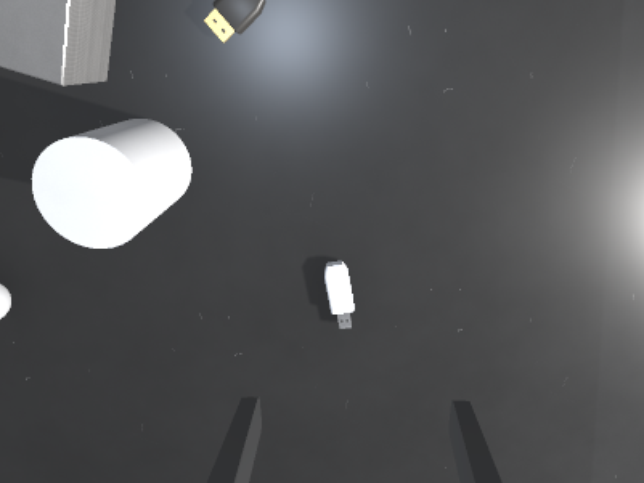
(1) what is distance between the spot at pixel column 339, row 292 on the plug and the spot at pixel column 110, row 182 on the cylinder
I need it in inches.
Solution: 5.7 in.
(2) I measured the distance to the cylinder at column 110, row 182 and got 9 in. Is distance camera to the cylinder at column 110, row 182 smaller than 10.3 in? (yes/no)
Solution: Yes.
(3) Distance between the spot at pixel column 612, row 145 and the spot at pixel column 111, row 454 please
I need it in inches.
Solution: 16 in.
